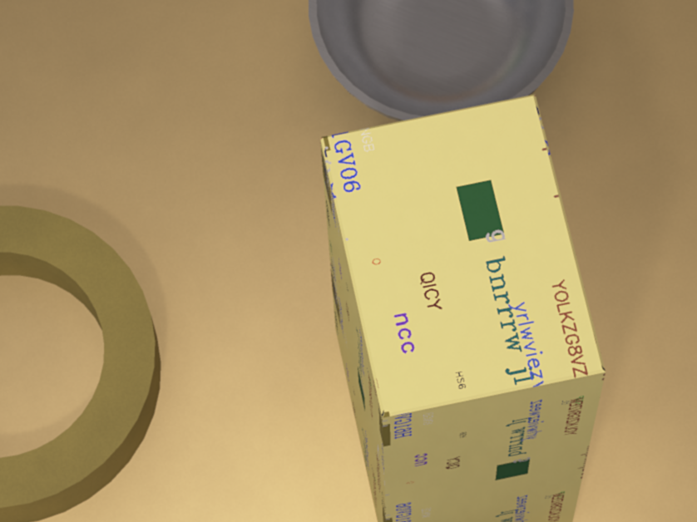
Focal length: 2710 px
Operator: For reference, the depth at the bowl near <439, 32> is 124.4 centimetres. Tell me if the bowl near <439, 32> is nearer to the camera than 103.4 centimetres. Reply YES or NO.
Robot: NO.
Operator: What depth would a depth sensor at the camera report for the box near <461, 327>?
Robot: 96.7 centimetres.
